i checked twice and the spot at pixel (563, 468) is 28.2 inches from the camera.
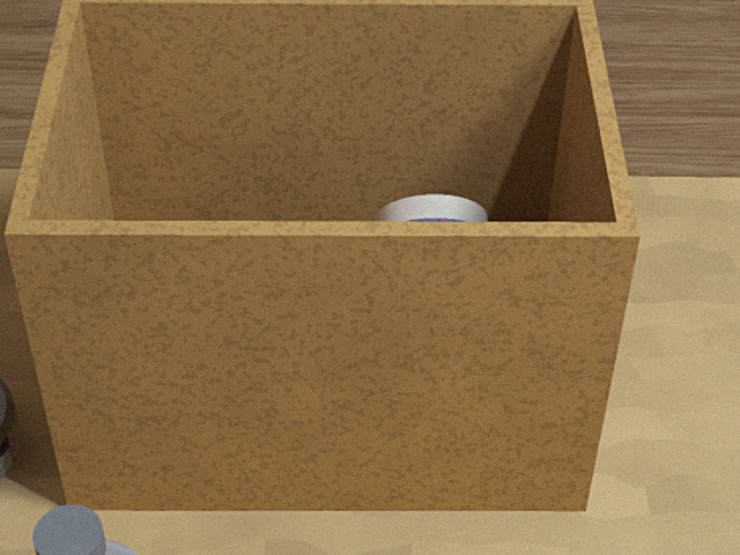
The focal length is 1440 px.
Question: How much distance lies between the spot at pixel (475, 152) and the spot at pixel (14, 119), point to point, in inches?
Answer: 47

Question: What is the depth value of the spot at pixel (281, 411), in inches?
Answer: 26.9

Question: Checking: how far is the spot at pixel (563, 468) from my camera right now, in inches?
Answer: 28.2

